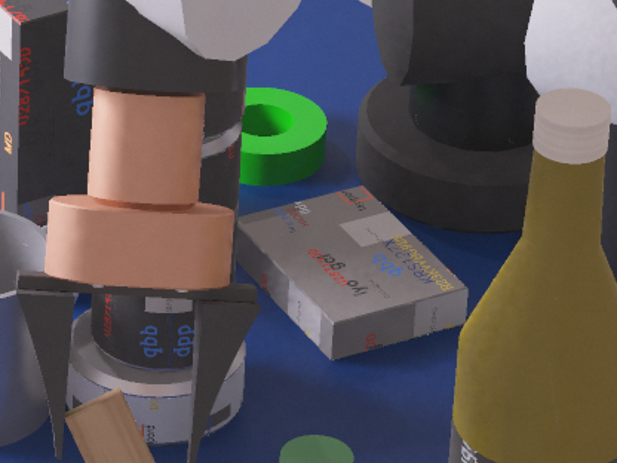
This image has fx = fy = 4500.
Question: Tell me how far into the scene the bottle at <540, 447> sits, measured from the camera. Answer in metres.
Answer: 1.82 m.

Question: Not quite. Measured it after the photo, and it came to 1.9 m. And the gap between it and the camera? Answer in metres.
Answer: 1.9 m.

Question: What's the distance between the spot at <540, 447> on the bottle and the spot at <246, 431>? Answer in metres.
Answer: 0.32 m.

